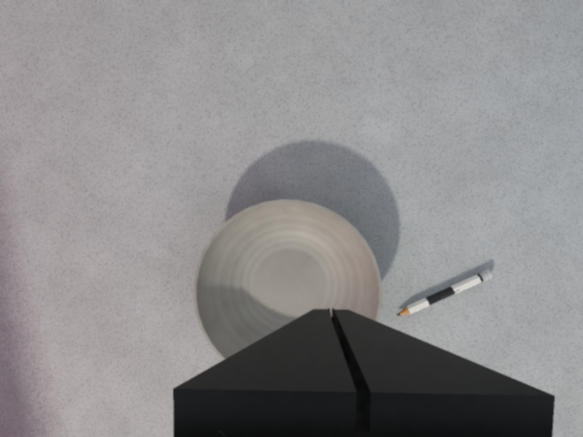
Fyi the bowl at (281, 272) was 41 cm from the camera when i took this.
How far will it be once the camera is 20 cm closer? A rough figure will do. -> 21 cm
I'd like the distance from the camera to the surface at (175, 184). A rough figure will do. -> 42 cm
